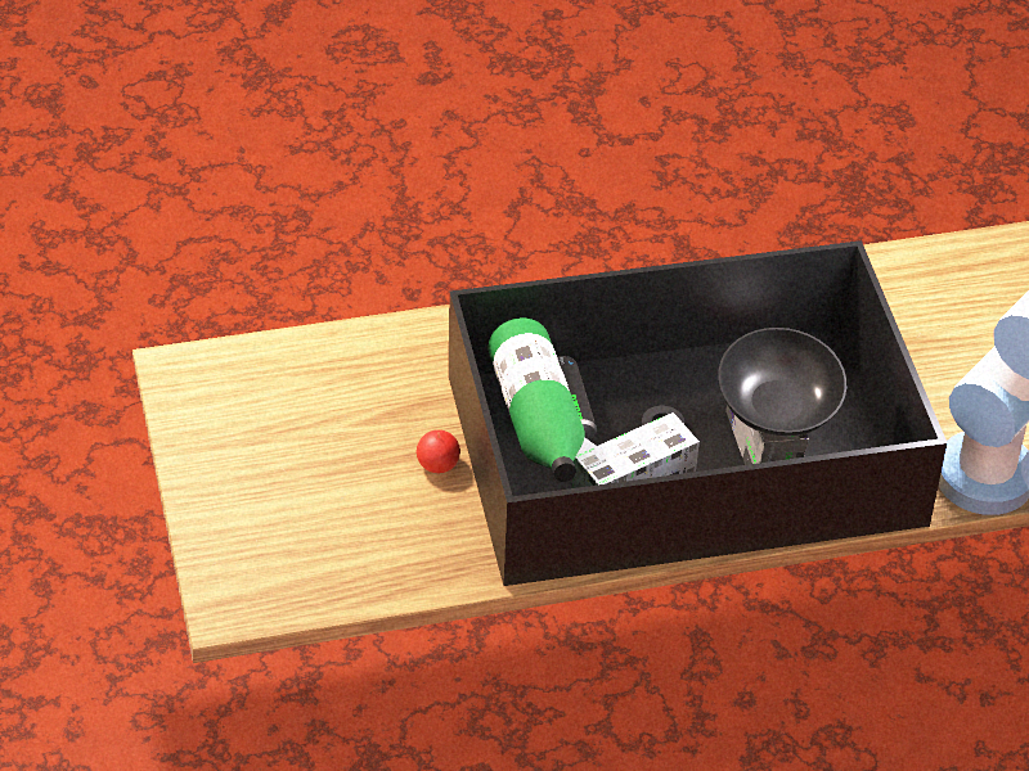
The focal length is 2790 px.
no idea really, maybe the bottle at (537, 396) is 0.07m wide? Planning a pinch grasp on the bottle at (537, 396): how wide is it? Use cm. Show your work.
Depth ≈ 378.4 cm
Edge pixels: (509, 411), (568, 389)
Size in the image = √((568 − 509)² + (411 − 389)²) = 63 px
Actual size = depth × size in the image / focal length = 378.4 × 63 / 2790 = 8.5 cm
